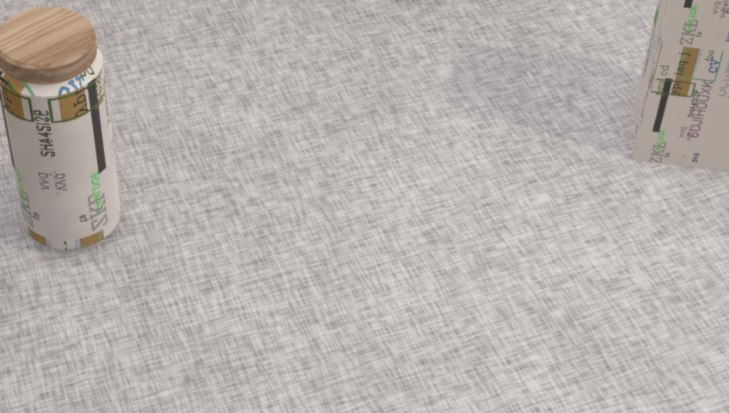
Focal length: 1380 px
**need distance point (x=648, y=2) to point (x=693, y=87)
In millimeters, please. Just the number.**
203

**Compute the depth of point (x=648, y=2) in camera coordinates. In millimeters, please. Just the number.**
1098

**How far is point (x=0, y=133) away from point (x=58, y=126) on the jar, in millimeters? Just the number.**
171

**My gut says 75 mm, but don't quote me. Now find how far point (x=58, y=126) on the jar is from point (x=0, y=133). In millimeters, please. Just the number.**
171

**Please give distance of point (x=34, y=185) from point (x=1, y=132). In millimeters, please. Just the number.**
135

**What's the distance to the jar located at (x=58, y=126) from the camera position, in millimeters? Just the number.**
803

